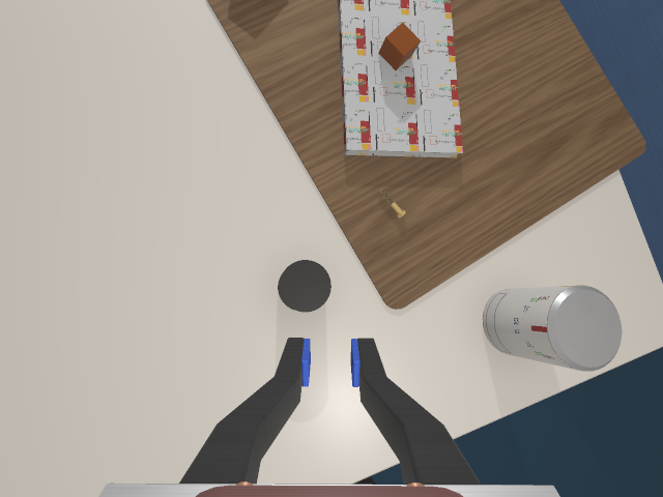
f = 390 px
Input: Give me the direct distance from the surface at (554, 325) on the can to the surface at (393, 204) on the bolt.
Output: 19.3 centimetres
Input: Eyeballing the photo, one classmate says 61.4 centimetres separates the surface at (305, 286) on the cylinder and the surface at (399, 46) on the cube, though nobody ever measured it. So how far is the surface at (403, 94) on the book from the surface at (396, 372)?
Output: 30.5 centimetres
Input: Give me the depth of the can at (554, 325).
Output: 33.3 centimetres
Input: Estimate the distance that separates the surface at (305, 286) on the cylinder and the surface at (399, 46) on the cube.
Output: 27.2 centimetres
